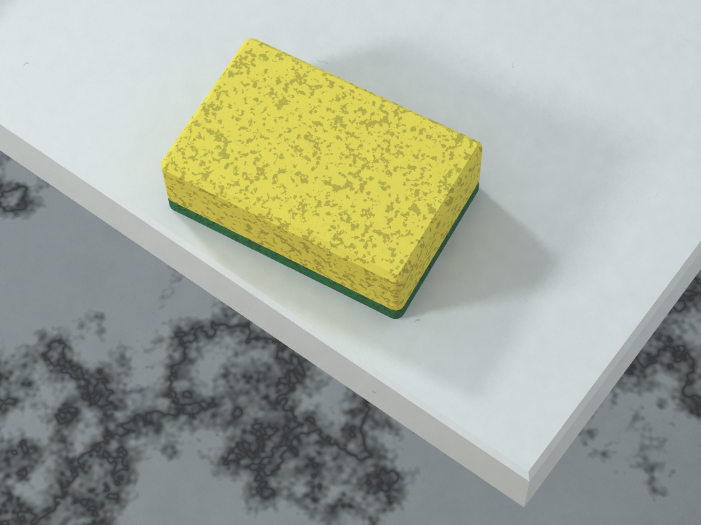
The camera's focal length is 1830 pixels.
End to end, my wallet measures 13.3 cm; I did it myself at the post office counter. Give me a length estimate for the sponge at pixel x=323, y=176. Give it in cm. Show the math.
Distance from the camera: about 65.2 cm
Opposite edges: (196, 111), (450, 237)
Size in pixels = sqrt((450 - 196)^2 + (237 - 111)^2) = 284 px
Physical size = distance from the camera * size in pixels / focal length = 65.2 * 284 / 1830 = 10.1 cm
